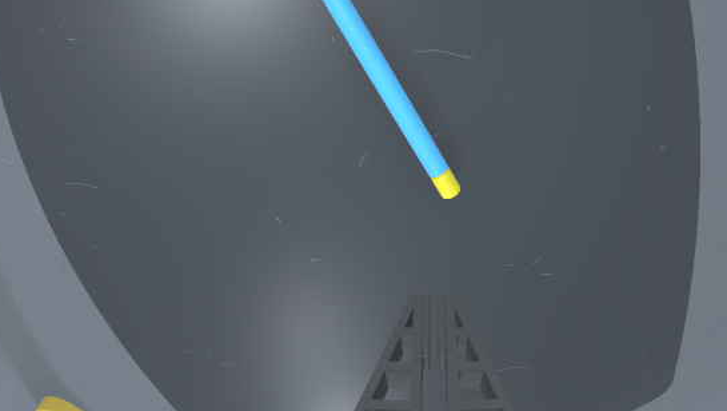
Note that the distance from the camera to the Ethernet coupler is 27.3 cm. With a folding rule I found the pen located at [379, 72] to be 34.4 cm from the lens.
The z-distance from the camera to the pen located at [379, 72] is 34.4 cm.
